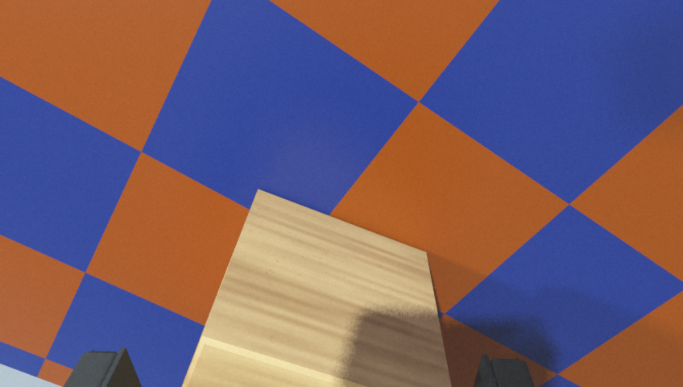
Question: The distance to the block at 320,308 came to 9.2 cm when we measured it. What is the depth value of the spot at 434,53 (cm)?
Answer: 9.7 cm

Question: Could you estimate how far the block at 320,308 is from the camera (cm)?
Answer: 9.2 cm

